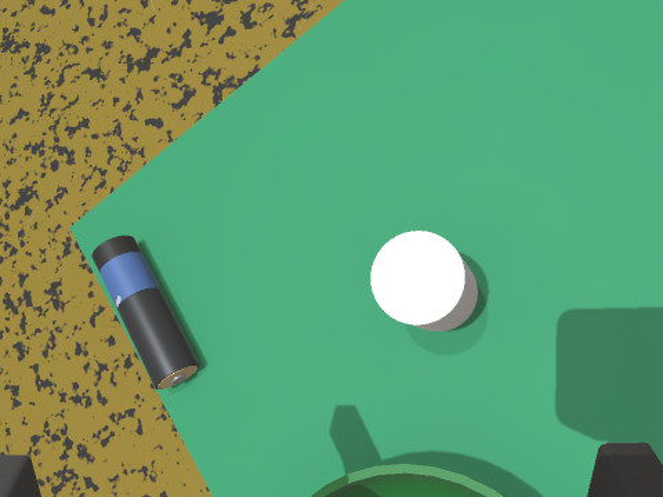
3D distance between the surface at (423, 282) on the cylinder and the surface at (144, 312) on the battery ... 130 millimeters.
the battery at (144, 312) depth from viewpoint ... 285 millimeters.
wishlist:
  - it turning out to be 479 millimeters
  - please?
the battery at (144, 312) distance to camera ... 285 millimeters.
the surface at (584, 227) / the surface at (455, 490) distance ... 111 millimeters.
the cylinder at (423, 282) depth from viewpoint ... 222 millimeters.
